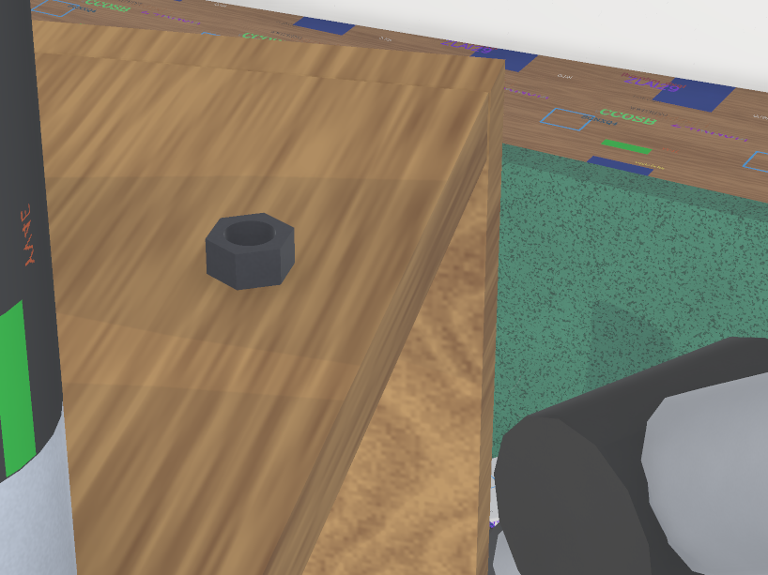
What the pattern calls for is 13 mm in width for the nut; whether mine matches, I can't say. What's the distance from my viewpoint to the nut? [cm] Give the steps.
Physical span ≈ 1.8 cm
Endpoints: (205, 254), (293, 248)
Span in pixels = √((293 − 205)² + (254 − 248)²) = 88 px
Focal length ≈ 2300 px
Depth = focal length × physical span / span in pixels = 2300 × 1.8 / 88 = 47.0 cm
